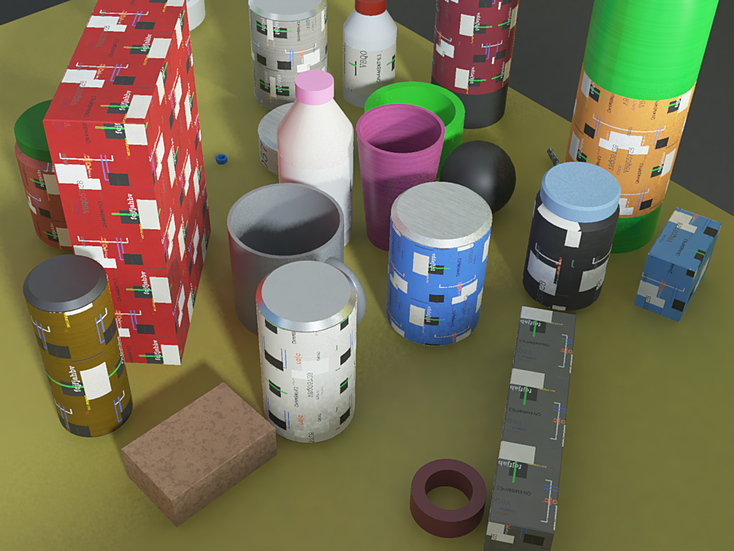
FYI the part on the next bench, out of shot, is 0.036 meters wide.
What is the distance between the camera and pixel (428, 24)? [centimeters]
235.7
